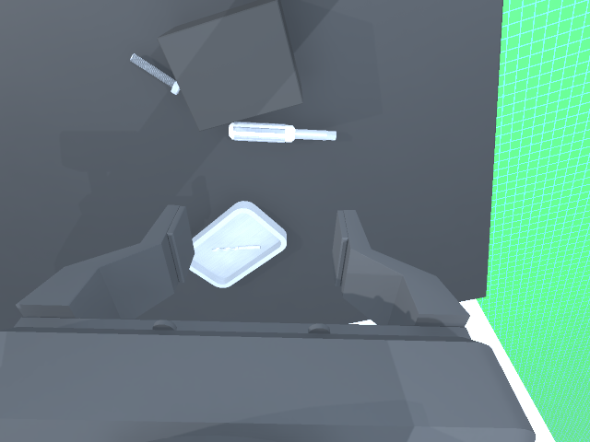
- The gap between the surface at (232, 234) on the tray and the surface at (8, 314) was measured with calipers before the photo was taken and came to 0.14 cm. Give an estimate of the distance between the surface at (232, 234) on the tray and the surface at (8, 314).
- Roughly 39.6 cm. The 0.14 cm figure must have the wrong number or unit.
